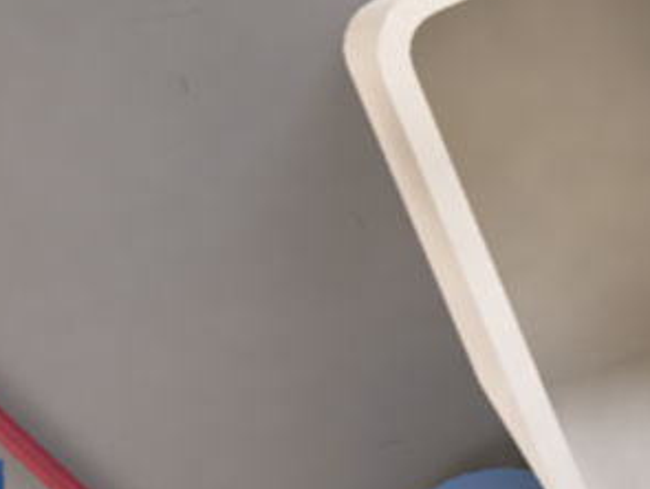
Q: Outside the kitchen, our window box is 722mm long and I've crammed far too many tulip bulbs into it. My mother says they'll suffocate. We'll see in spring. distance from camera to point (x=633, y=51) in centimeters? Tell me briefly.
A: I'd estimate 21.1 cm.
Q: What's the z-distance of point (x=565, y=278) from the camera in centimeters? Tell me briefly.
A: Around 22 cm.
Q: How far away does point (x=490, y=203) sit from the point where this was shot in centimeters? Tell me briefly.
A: 21.6 cm from the camera.
